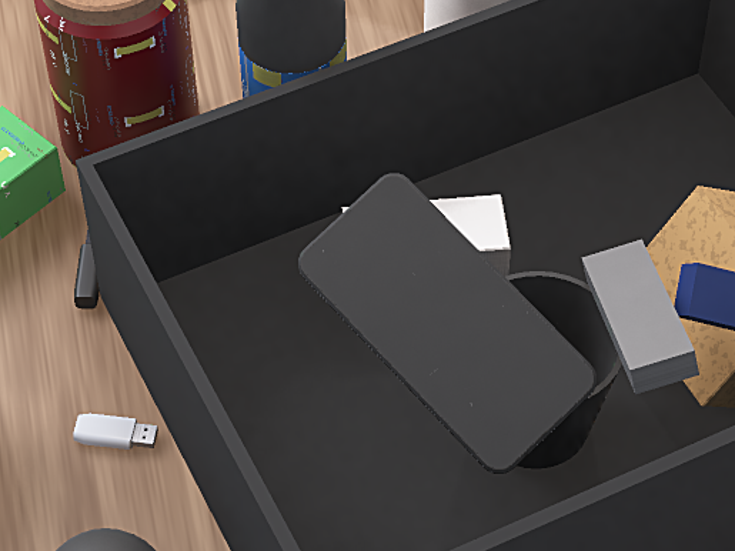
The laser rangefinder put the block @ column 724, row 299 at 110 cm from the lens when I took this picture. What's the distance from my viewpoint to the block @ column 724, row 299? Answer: The camera is 110 cm from the block @ column 724, row 299.
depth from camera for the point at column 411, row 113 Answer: The camera is 124.8 cm from the point at column 411, row 113.
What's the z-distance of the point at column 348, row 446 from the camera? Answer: 118.1 cm.
